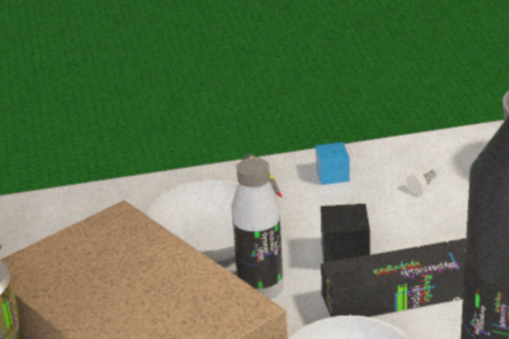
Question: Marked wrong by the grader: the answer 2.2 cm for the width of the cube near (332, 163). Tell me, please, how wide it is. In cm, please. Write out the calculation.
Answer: Distance ≈ 134.5 cm
Endpoints: (315, 165), (349, 161)
Size in pixels = √((349 − 315)² + (165 − 161)²) = 34 px
Focal length ≈ 1240 px
Physical size = distance × size in pixels ÷ focal length = 134.5 × 34 ÷ 1240 = 3.7 cm
